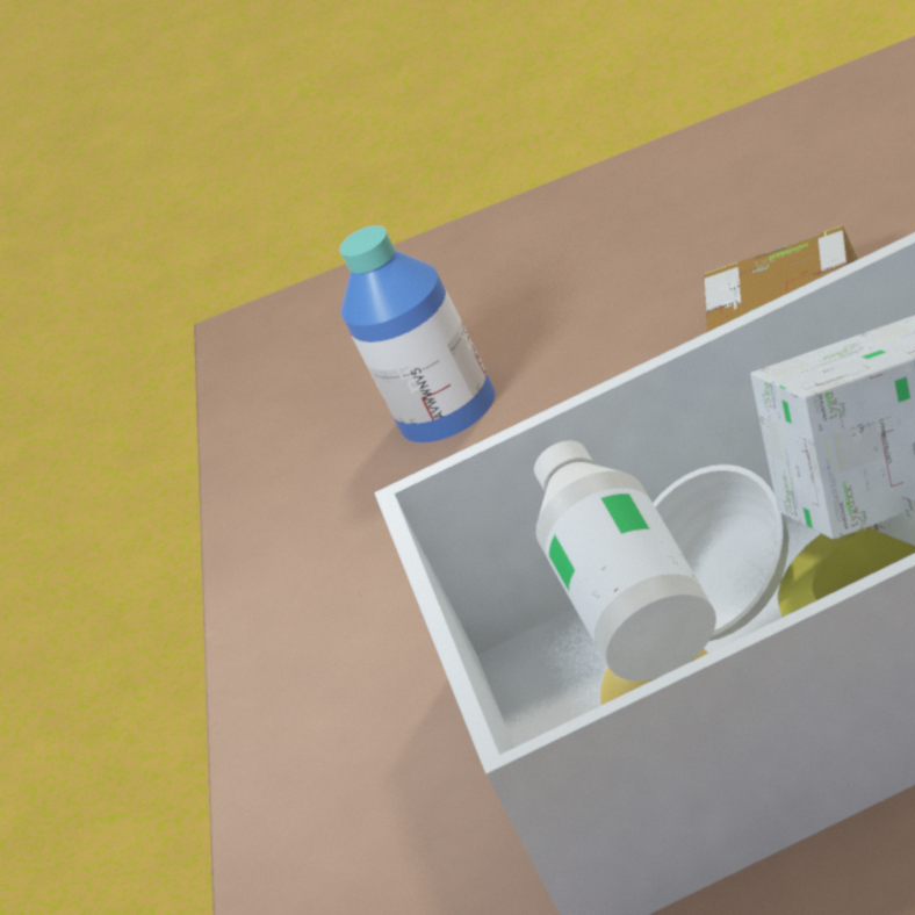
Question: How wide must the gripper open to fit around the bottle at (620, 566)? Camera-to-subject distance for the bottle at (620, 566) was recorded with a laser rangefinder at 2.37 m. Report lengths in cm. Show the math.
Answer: Depth = 237.0 cm (from the question)
Opposite edges: (563, 586), (666, 528)
Apparent size = sqrt((666 - 563)**2 + (586 - 528)**2) = 118 px
Focal length ~ 4590 px
Real size = depth * apparent size / focal length = 237.0 * 118 / 4590 = 6.1 cm
